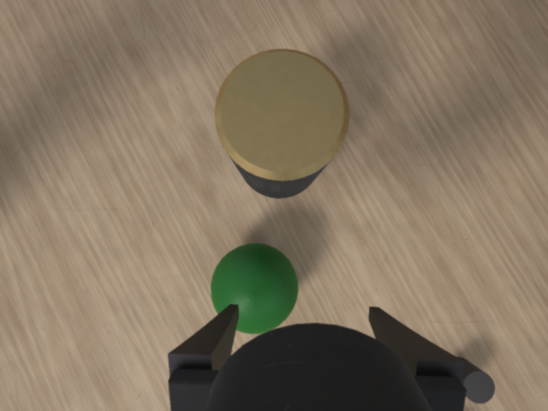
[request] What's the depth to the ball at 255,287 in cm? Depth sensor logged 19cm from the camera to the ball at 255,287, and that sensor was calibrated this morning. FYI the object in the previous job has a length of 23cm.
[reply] 19cm
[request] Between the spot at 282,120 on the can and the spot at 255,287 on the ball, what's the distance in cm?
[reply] ~10.6cm
